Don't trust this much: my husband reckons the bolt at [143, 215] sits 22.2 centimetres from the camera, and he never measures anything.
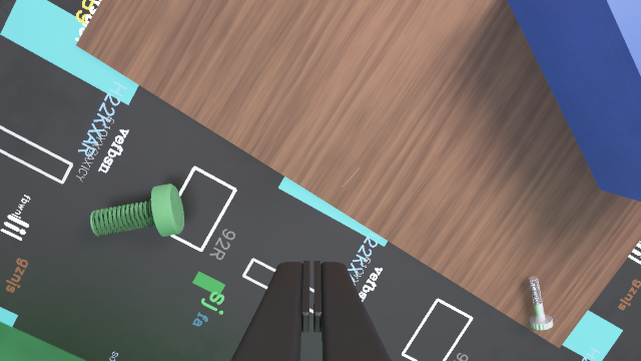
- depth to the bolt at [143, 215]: 28.4 centimetres.
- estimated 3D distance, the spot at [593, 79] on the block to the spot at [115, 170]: 28 centimetres.
